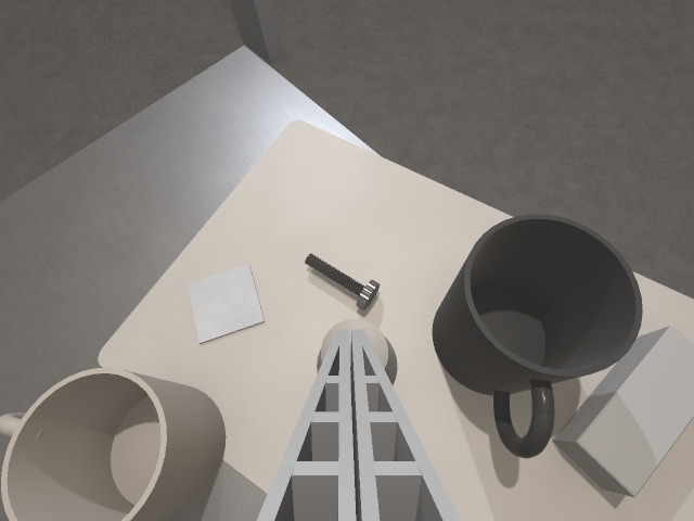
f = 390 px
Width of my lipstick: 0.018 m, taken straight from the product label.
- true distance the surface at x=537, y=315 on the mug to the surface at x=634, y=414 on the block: 0.084 m.
